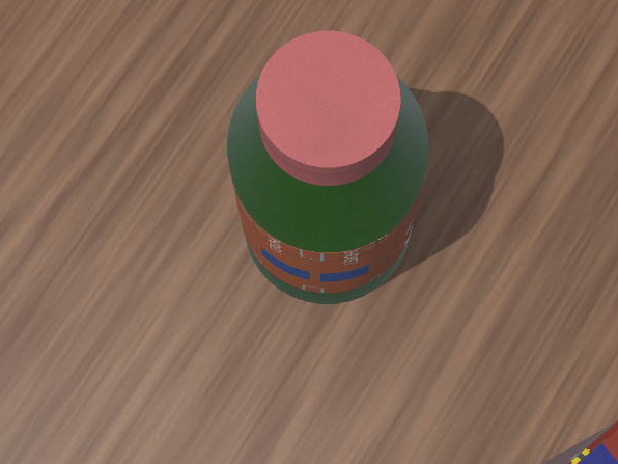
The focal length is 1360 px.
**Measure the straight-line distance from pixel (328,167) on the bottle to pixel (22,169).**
13.4 cm

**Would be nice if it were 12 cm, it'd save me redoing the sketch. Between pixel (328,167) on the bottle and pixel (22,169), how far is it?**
13.4 cm

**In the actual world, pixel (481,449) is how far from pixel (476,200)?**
6.9 cm

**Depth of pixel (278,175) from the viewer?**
29.5 cm

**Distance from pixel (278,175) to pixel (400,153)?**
2.7 cm

